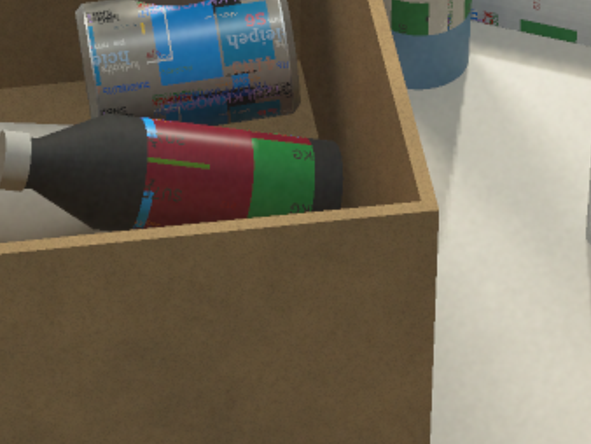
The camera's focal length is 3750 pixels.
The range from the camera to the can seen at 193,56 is 194 cm.
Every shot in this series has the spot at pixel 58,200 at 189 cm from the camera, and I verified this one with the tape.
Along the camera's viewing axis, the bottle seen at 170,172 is 188 cm out.
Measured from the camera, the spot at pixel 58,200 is 189 cm away.
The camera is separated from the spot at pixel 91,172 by 188 cm.
